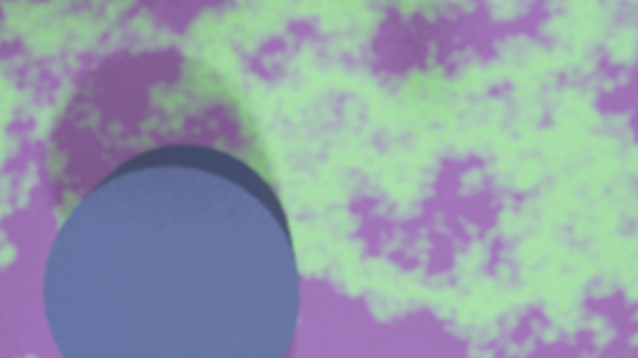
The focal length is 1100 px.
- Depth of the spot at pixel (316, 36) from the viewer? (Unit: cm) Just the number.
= 19.5
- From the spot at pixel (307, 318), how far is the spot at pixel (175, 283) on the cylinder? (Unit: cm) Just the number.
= 4.2
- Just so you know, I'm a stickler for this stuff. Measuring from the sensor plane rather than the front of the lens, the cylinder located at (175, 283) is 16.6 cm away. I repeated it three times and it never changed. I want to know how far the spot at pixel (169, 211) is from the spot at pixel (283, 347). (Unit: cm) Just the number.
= 2.7
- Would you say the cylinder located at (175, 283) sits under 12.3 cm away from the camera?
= no
